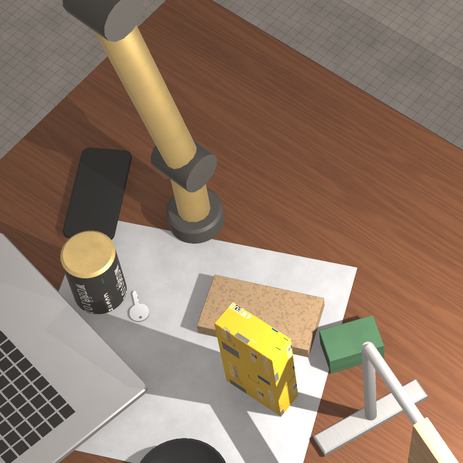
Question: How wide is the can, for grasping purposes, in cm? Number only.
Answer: 7

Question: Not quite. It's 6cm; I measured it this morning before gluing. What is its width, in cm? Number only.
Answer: 6

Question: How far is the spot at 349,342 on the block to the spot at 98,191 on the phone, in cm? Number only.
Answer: 38

